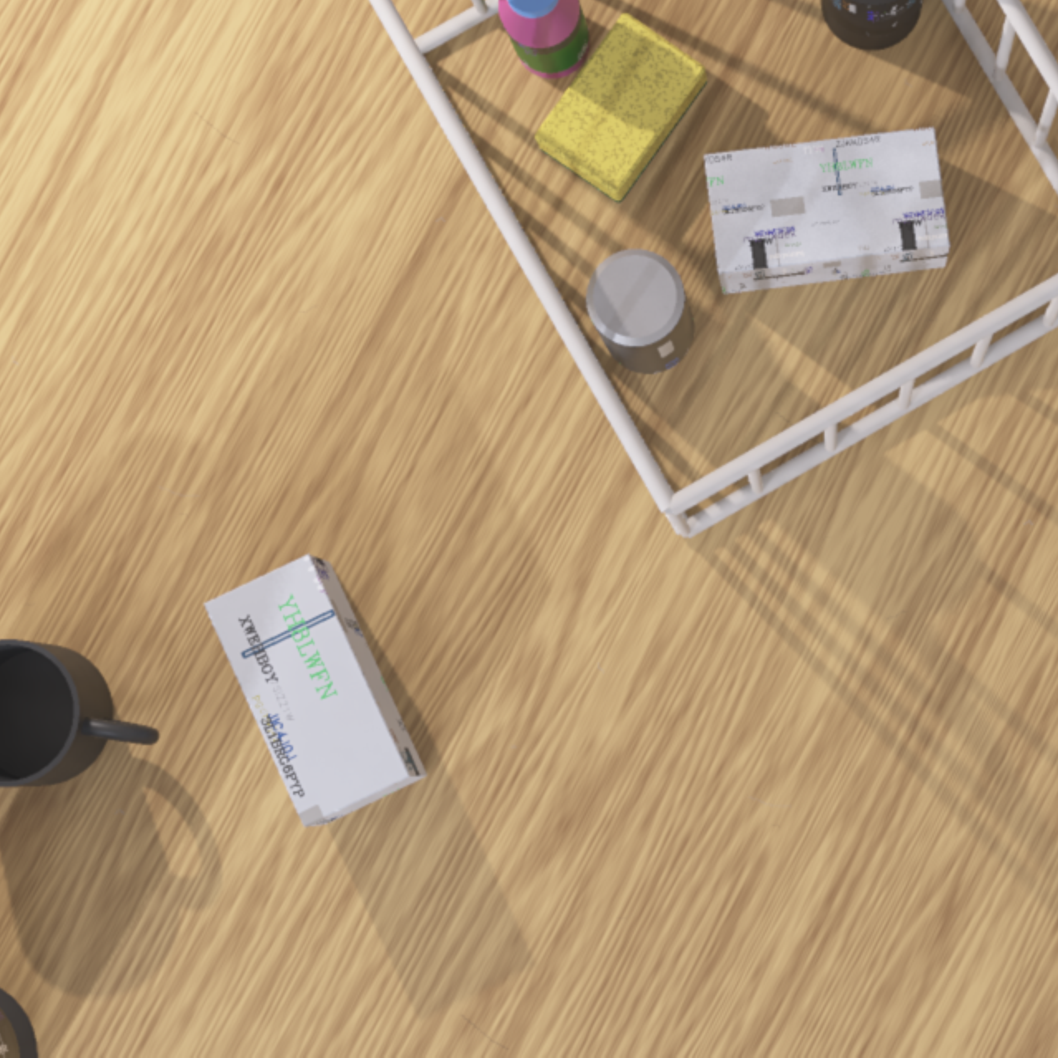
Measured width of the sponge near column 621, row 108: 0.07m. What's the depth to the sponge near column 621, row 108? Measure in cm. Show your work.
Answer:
Real size = 7.0 cm (given)
Endpoints: (578, 76), (665, 139)
Apparent size = √((665 - 578)² + (139 - 76)²) = 107 px
Focal length ≈ 3180 px
Distance from the camera = focal length · real size / apparent size = 3180 · 7.0 / 107 = 208.0 cm
